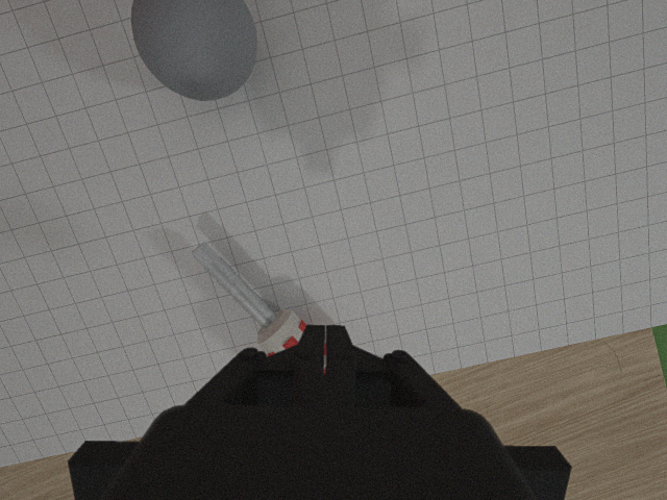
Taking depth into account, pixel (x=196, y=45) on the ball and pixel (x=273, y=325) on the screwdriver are 5 in apart.
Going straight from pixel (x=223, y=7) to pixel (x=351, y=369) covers 5 in.
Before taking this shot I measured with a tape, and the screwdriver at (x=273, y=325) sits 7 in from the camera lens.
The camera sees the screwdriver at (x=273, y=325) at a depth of 7 in.
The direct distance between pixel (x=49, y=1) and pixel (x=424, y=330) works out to 10 in.
